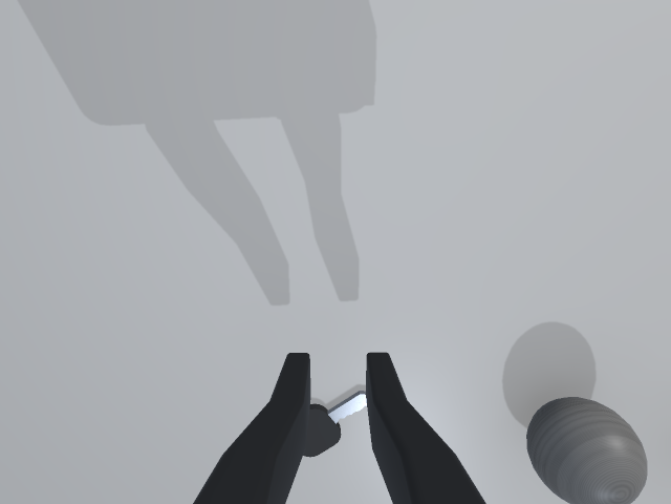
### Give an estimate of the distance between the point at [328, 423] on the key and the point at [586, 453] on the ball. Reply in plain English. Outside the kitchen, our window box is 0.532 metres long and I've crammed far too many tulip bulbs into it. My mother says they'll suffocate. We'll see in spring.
It comes to 0.103 metres.

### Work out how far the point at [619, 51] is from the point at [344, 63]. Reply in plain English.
Looks like 0.101 metres.

